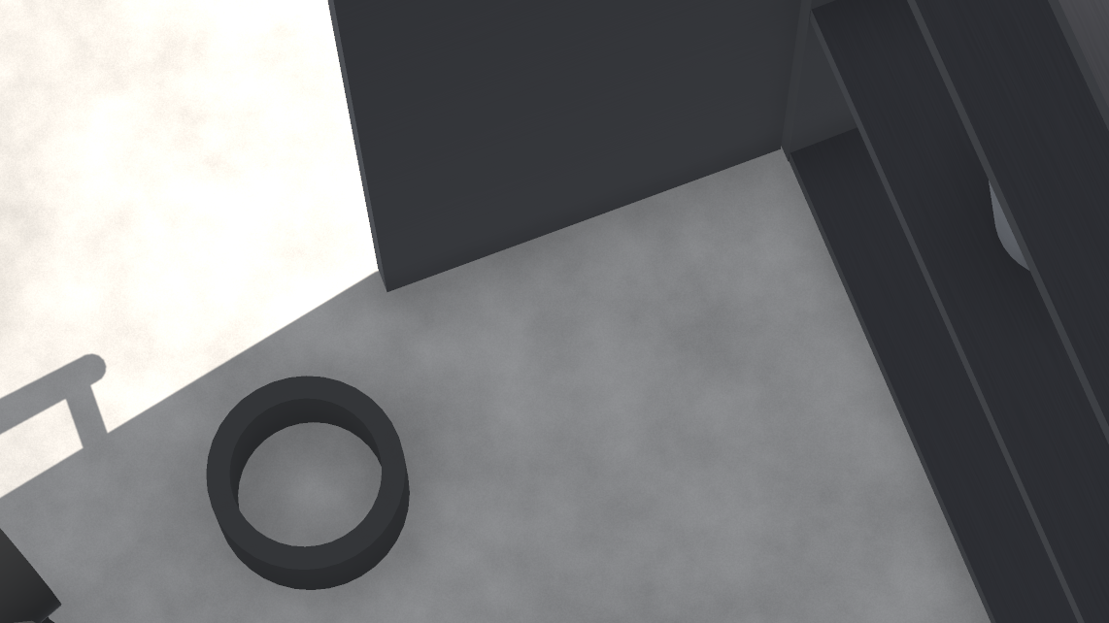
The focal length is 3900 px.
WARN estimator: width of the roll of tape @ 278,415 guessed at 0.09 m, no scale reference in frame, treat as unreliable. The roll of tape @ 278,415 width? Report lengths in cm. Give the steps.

Distance from the camera ≈ 194.2 cm
Edge pixels: (211, 507), (404, 459)
Size in the image = √((404 − 211)² + (507 − 459)²) = 199 px
Actual size = distance from the camera × size in the image / focal length = 194.2 × 199 / 3900 = 9.9 cm
